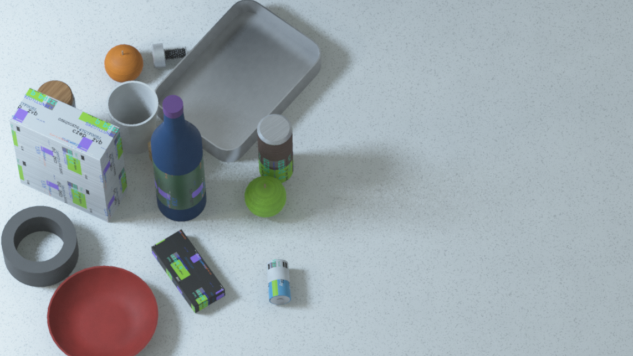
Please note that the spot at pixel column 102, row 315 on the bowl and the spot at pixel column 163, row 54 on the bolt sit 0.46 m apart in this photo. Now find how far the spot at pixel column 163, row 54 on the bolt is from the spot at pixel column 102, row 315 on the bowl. 0.46 m
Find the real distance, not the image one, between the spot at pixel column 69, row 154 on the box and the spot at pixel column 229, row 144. ~0.32 m
